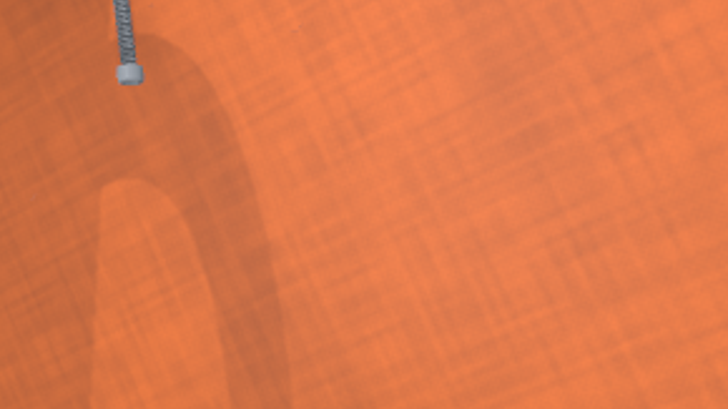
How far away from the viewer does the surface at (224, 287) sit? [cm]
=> 11.9cm
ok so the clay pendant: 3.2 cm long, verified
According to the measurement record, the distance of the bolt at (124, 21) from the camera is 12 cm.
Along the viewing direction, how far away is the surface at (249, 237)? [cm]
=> 11.7cm
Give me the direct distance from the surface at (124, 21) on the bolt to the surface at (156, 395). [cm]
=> 6.8cm
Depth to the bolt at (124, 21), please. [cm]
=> 12cm
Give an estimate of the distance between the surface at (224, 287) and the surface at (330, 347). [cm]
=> 2.2cm
